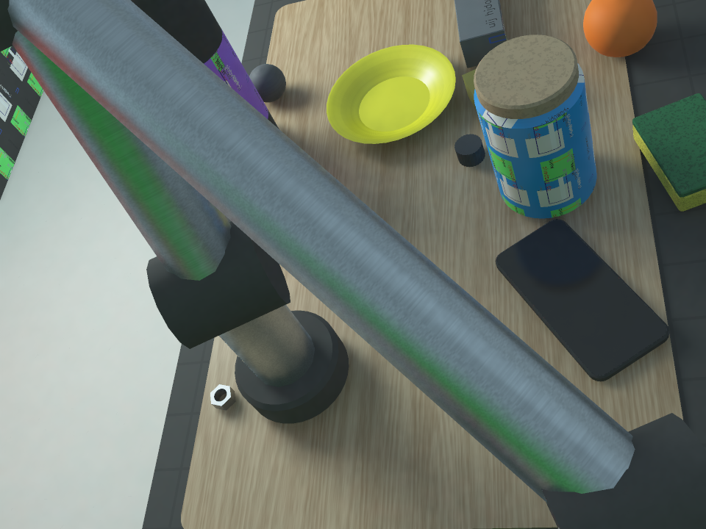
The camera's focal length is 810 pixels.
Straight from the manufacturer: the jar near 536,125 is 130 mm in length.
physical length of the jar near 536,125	130 mm
